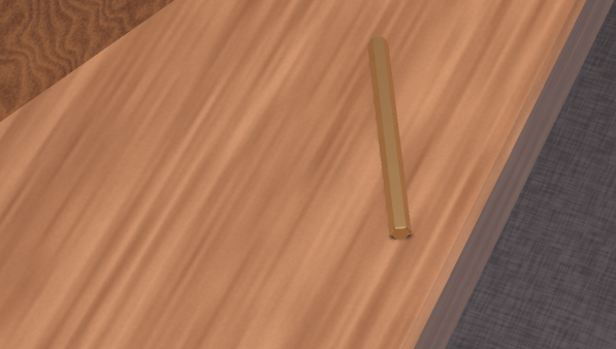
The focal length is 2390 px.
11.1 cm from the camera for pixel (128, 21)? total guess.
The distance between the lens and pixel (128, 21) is 61.4 cm.
